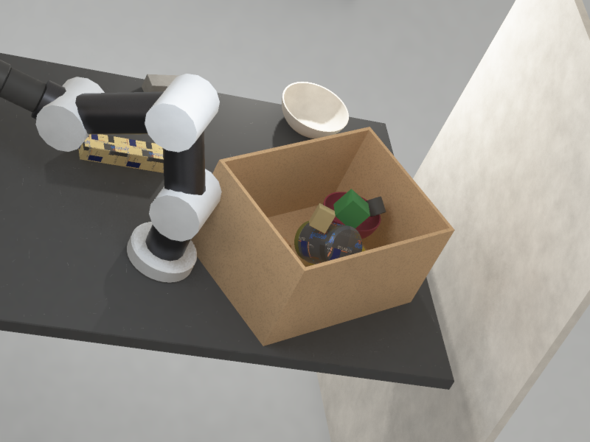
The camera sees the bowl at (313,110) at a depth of 4.51 m.
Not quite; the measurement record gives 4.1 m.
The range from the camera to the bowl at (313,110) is 4.1 m.
